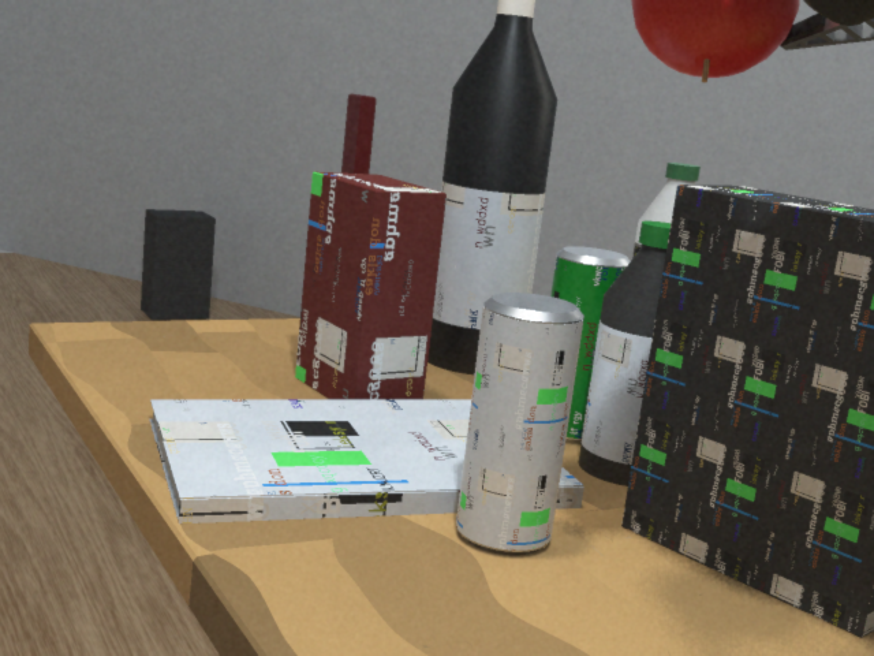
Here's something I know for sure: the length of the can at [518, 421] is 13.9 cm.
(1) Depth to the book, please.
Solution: 64.8 cm.
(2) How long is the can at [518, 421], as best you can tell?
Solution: 13.9 cm.
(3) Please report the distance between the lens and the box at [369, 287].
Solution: 75.8 cm.
